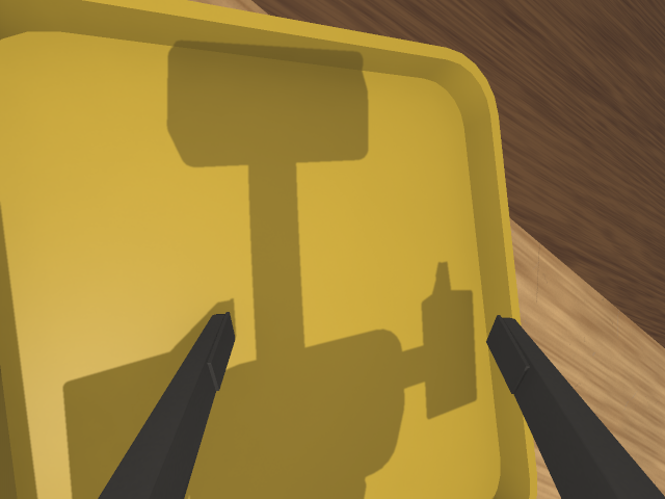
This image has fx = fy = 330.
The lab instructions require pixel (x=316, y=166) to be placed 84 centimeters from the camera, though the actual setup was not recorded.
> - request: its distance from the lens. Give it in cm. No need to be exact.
11 centimeters
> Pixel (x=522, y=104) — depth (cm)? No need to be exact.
16 centimeters
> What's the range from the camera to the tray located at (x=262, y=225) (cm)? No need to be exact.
11 centimeters
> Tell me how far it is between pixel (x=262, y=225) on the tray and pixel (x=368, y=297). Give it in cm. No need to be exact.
5 centimeters
